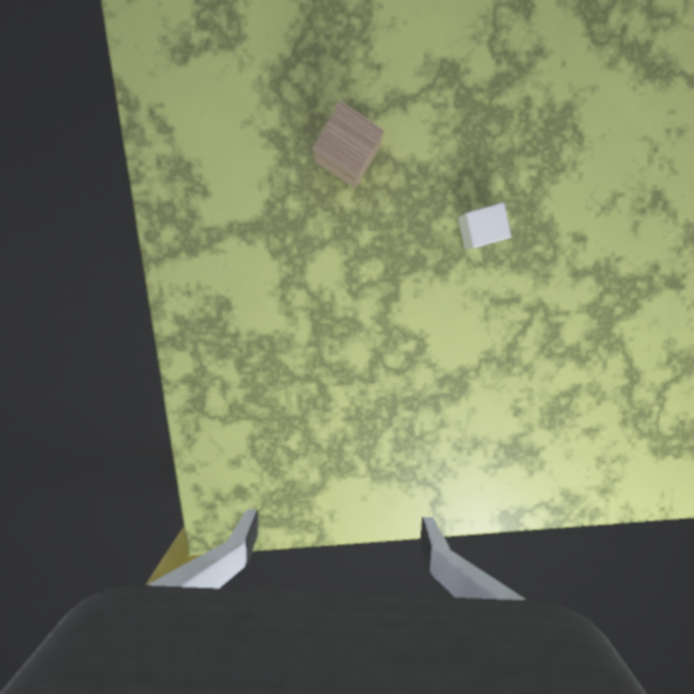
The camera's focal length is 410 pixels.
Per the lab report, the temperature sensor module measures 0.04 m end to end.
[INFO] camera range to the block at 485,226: 0.337 m.
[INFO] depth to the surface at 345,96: 0.344 m.
